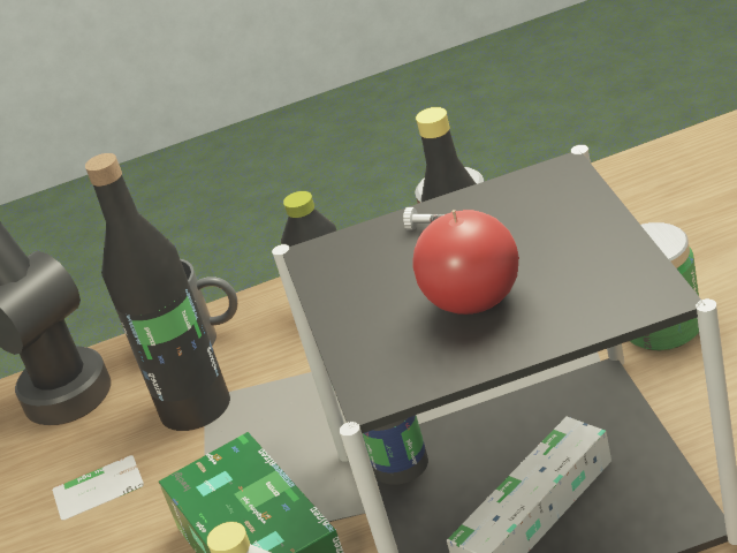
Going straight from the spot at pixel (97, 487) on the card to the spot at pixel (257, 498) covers 24 cm.
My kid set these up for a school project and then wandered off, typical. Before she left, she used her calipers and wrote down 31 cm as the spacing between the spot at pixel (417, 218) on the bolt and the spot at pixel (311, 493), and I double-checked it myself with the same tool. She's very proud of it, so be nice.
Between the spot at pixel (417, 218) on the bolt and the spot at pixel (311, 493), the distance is 31 cm.
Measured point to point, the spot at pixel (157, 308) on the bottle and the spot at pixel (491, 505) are 40 cm apart.
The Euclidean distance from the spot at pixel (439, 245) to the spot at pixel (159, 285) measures 41 cm.
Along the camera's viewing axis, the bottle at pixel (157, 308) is 148 cm out.
